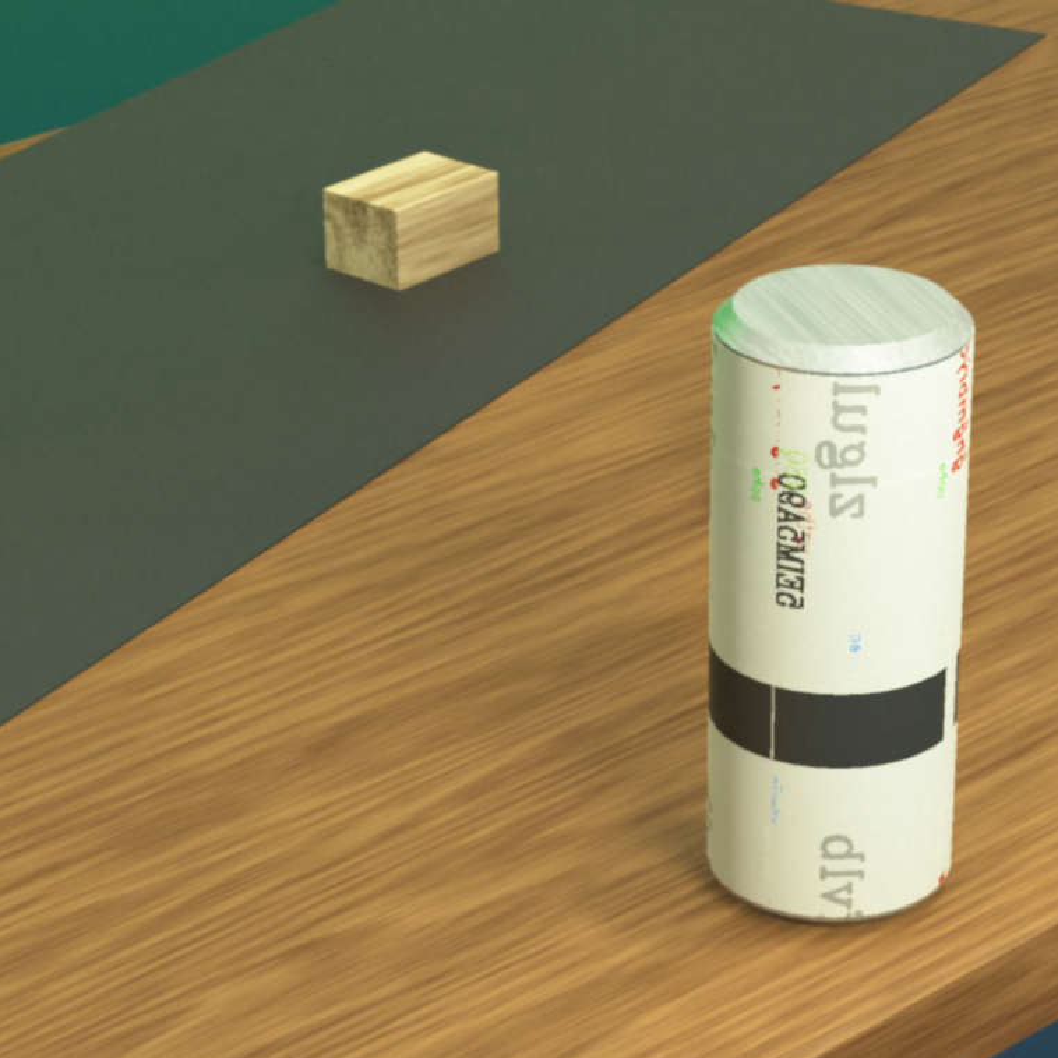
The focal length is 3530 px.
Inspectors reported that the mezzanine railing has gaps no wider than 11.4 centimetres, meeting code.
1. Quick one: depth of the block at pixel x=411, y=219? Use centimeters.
Its depth is about 108.8 centimetres.
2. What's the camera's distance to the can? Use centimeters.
I'd estimate 71.5 centimetres.
